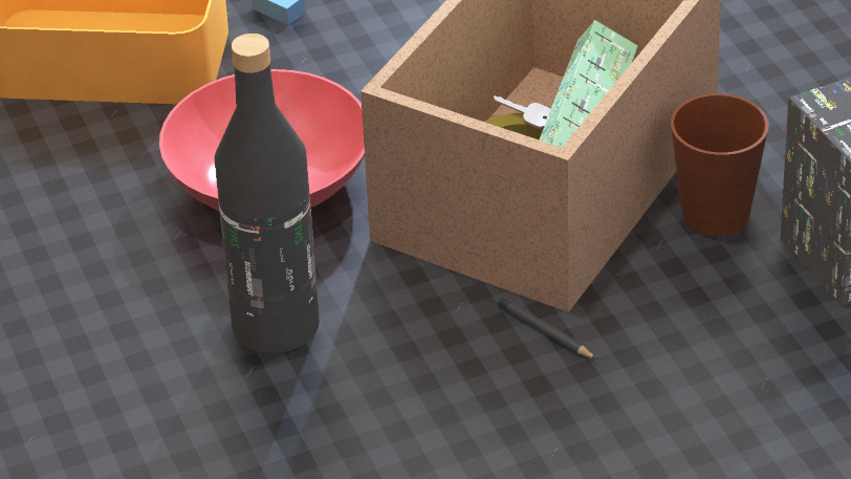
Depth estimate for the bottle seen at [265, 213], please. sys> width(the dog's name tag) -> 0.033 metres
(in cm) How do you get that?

True size ≈ 7.4 cm
Edges: (218, 196), (308, 189)
Size in the image = √((308 − 218)² + (196 − 189)²) = 90 px
Focal length ≈ 2690 px
Depth = focal length × true size / size in the image = 2690 × 7.4 / 90 = 221.2 cm
